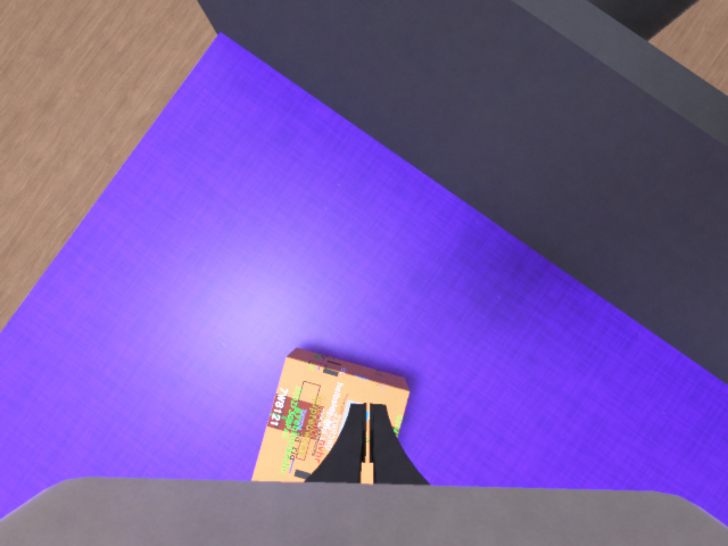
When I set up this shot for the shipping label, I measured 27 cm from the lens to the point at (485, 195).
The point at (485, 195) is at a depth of 27 cm.
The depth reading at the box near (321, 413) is 26.5 cm.
